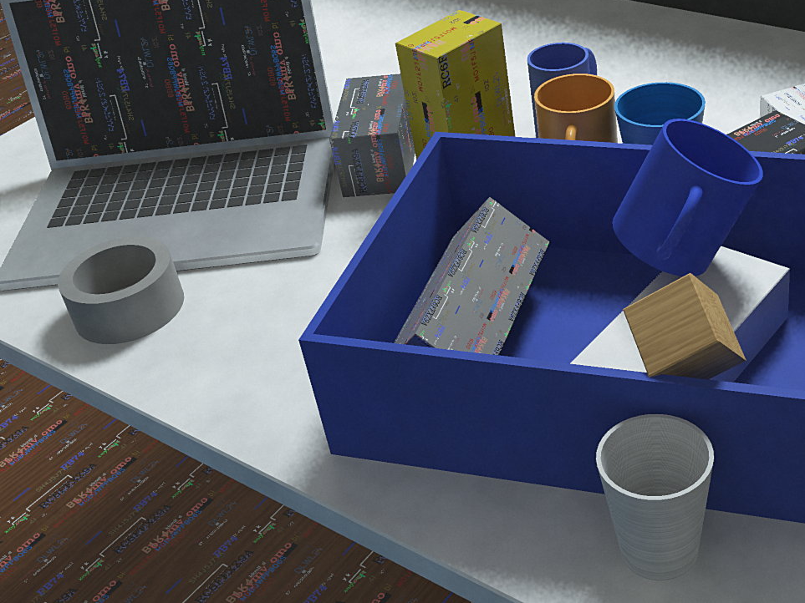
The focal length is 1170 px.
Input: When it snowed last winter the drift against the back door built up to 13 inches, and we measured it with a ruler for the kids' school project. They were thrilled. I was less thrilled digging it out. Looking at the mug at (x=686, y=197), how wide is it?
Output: Around 3.4 inches
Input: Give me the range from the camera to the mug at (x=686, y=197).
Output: Around 36 inches
